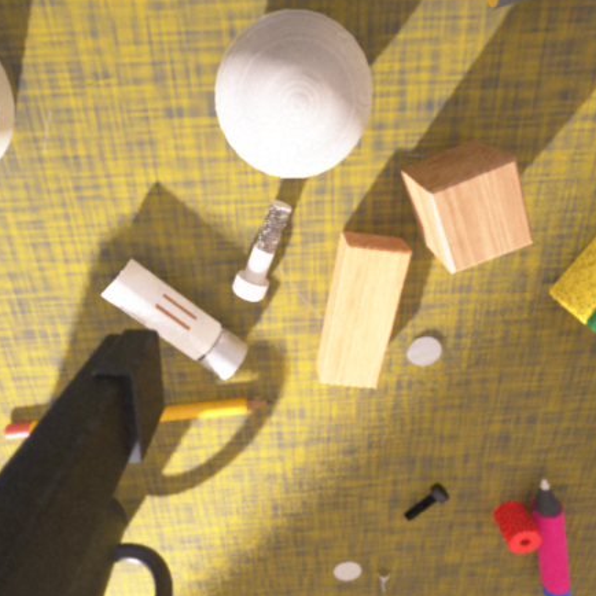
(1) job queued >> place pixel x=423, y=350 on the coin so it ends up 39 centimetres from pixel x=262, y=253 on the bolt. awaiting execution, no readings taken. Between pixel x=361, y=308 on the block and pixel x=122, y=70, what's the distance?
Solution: 14.2 centimetres.
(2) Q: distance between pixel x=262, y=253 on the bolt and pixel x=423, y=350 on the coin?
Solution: 10.3 centimetres.
